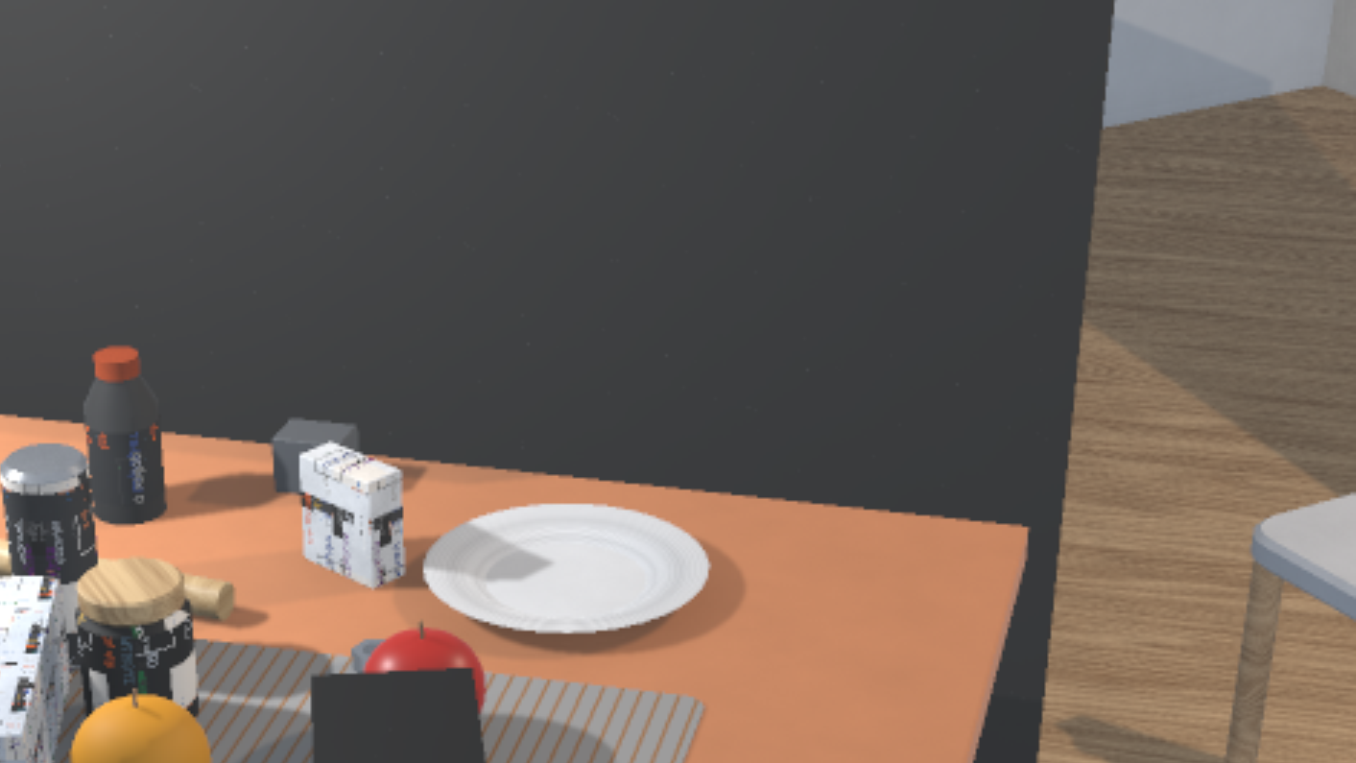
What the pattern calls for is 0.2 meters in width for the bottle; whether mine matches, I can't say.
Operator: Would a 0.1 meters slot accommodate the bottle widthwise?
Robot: Yes
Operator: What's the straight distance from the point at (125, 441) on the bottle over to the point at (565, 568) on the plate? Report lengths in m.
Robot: 0.31 meters
